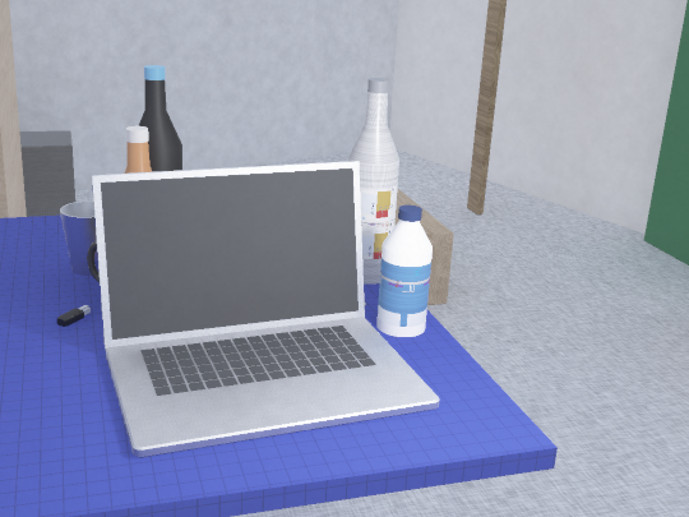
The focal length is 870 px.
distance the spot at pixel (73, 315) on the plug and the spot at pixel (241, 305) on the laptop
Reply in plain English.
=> I get 225 mm.
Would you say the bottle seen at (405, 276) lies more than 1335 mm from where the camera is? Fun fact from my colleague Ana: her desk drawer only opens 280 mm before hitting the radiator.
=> No
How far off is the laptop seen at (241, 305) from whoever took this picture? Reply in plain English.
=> That's 1109 mm.
